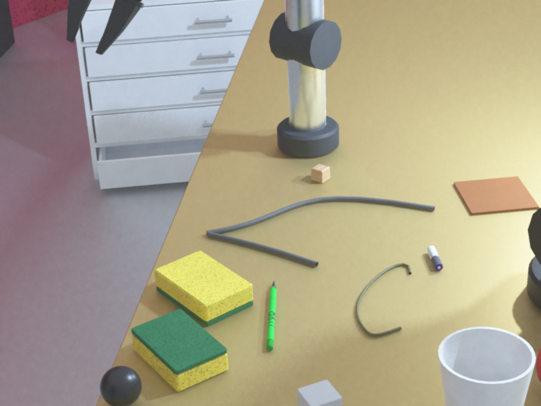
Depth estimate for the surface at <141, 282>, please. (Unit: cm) 269.3
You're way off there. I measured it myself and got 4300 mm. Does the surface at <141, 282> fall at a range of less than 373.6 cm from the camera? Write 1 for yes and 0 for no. 0
